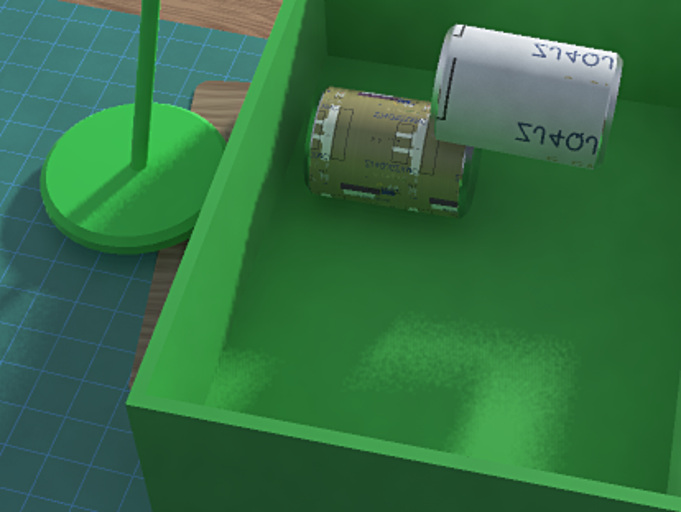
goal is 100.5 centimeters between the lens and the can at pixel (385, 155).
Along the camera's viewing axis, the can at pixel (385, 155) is 97.8 centimeters out.
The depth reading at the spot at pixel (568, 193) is 103.5 centimeters.
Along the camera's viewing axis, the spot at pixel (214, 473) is 83.8 centimeters out.
